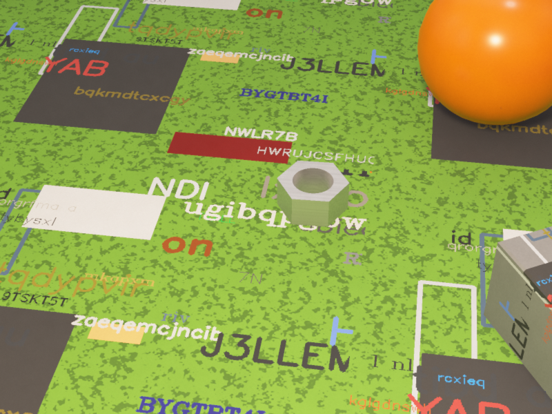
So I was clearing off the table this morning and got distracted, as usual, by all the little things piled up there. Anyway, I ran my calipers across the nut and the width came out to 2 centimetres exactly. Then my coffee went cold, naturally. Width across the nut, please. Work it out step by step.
Physical size ≈ 2.0 cm, as given
No estimate is needed, so the answer is 2.0 cm.
